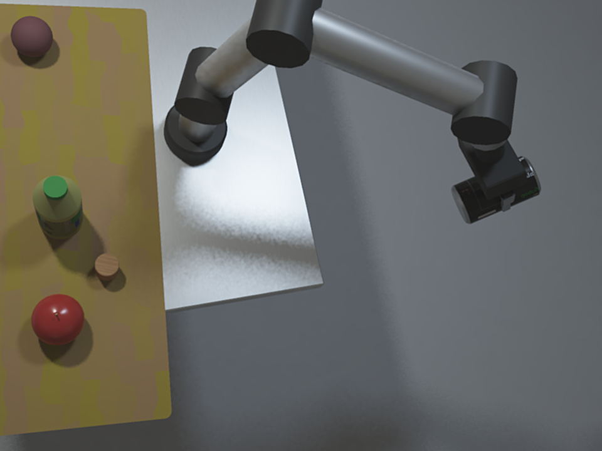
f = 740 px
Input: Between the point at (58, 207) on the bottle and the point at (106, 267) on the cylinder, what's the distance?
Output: Measured in 3D, the distance from the point at (58, 207) on the bottle to the point at (106, 267) on the cylinder is 12.2 centimeters.
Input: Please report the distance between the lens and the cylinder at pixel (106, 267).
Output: The camera is separated from the cylinder at pixel (106, 267) by 105.9 centimeters.
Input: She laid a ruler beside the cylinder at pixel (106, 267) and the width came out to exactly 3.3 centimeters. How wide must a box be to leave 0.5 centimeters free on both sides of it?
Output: Going by the figure you gave, it's 4.3 centimeters.
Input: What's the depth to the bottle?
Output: The distance between the lens and the bottle is 98.3 centimeters.
